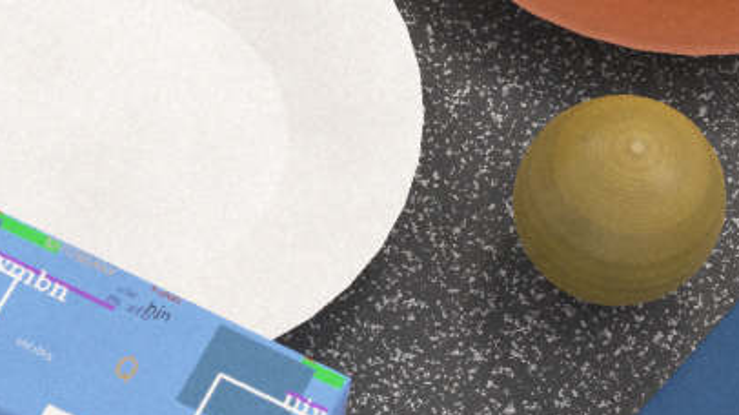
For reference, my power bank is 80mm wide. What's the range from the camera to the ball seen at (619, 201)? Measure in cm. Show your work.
Real size ~ 5.5 cm
Opposite edges: (514, 200), (725, 200)
Apparent size = 725 - 514 = 211 px
Focal length ~ 2470 px
Depth = focal length * real size / apparent size = 2470 * 5.5 / 211 = 64.4 cm
